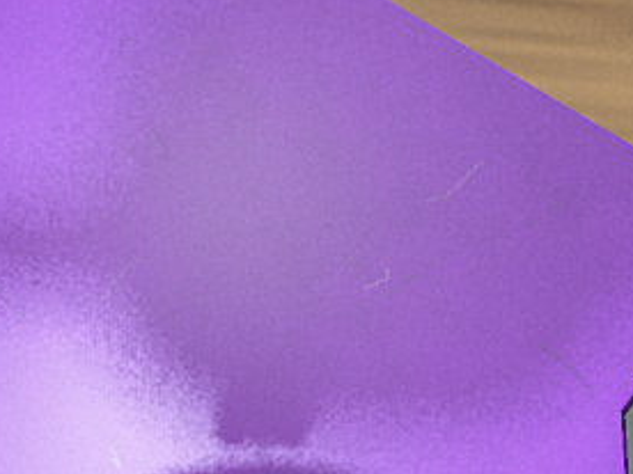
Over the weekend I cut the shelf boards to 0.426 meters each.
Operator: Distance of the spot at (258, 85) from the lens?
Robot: 0.169 meters
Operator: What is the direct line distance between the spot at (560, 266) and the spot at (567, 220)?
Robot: 0.008 meters
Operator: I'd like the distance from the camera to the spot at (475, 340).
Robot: 0.179 meters
